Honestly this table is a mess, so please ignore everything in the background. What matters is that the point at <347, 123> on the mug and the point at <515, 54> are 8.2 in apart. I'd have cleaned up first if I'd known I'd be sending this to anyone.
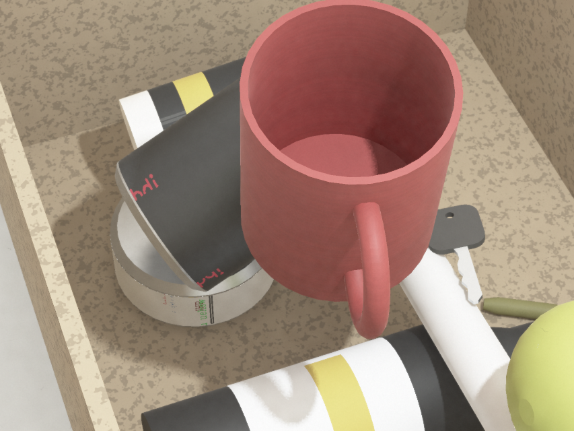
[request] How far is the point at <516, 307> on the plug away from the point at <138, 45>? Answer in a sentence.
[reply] I get 9.6 in.
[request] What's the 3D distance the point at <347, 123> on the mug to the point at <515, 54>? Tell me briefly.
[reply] Straight line: 8.2 in.
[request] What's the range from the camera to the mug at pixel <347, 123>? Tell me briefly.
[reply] 24.3 in.
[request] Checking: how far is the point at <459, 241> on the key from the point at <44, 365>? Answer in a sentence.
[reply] It comes to 8.6 in.
